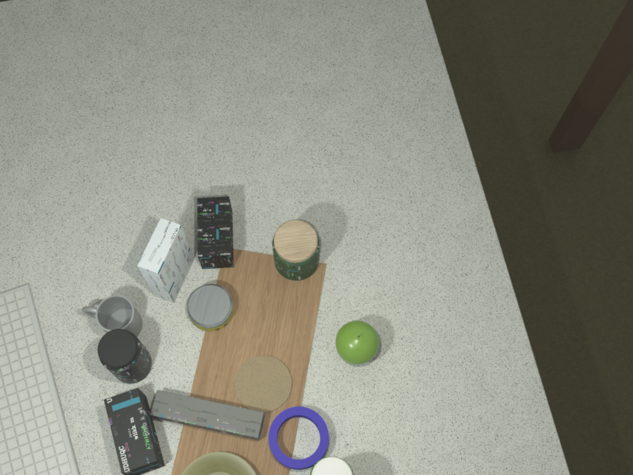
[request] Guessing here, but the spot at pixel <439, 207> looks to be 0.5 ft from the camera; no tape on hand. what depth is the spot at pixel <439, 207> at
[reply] The spot at pixel <439, 207> has a depth from the camera of 5.1 ft.
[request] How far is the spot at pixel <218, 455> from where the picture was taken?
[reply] The camera is separated from the spot at pixel <218, 455> by 4.4 ft.
